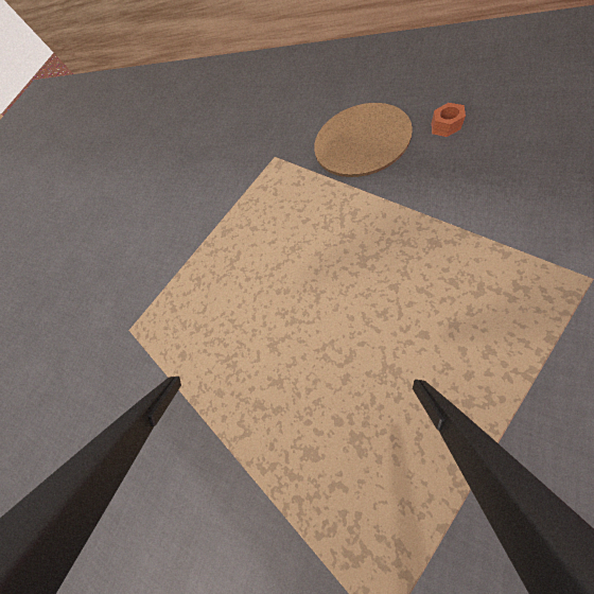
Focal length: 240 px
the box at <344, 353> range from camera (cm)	13.6
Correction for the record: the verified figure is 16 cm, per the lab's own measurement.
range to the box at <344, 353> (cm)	16
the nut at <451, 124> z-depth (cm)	27.6
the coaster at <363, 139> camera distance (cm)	31.6
